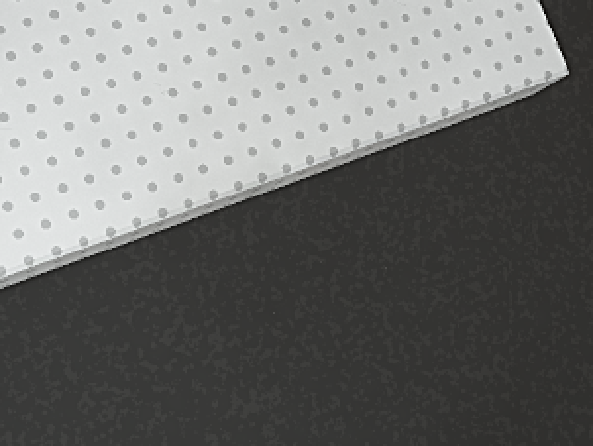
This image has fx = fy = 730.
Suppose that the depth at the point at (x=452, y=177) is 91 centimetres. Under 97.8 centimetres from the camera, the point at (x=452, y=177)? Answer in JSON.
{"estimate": true}
